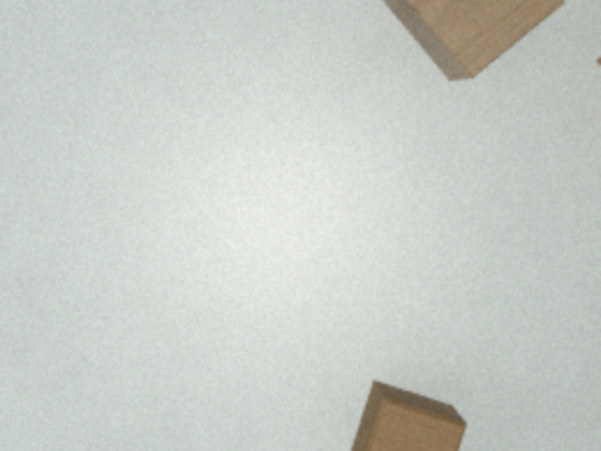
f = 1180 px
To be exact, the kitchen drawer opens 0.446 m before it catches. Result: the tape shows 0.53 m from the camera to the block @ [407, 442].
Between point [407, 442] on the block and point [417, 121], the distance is 0.144 m.
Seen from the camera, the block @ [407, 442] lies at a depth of 0.53 m.
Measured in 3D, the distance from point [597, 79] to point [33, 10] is 0.264 m.
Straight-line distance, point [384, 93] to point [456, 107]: 0.034 m.
